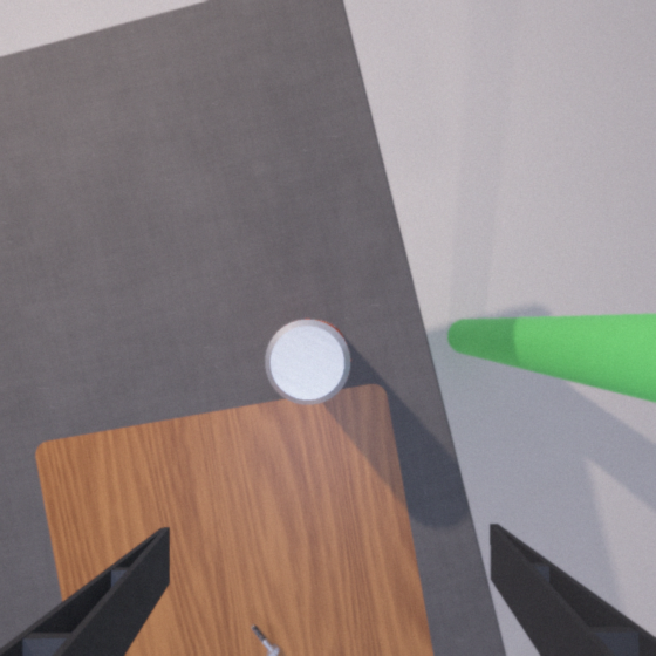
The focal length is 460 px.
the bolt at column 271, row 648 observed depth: 40.9 centimetres
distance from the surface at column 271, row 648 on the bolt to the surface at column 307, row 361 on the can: 29.9 centimetres
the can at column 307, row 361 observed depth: 27.9 centimetres
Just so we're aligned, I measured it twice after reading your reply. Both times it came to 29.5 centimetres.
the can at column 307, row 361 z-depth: 29.5 centimetres
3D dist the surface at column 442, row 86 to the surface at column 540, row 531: 122.6 centimetres
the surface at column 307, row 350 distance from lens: 29.5 centimetres
